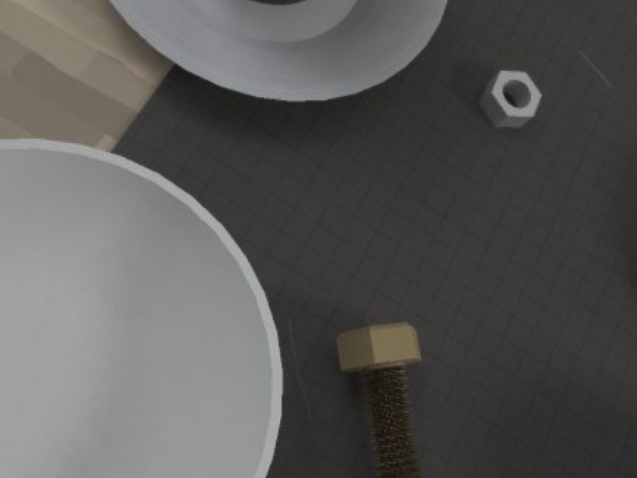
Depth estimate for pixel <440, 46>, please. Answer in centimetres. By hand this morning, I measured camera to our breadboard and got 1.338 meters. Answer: 30.4 cm
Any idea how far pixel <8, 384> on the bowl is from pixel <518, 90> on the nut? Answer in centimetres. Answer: 21.8 cm
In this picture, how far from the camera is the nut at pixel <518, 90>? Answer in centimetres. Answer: 30.3 cm
